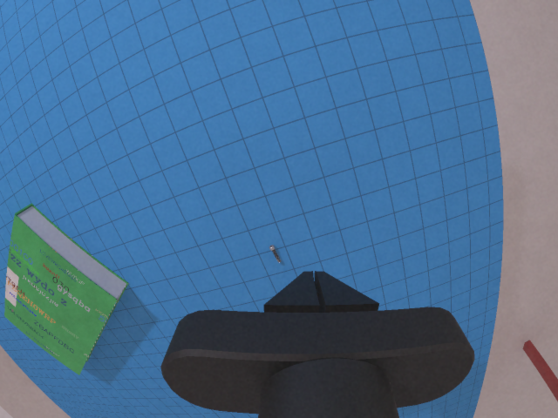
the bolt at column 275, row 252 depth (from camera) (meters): 0.255
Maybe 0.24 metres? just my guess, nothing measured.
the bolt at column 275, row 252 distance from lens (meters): 0.255
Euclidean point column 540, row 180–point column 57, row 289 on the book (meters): 1.522
